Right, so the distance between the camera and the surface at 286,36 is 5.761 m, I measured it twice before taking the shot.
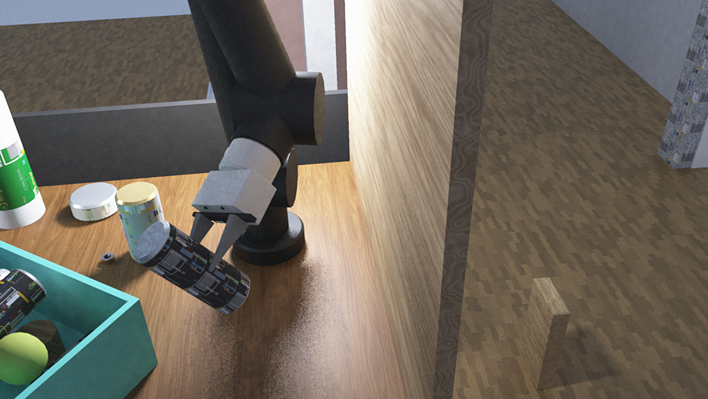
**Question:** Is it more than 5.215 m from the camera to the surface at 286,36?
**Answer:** yes

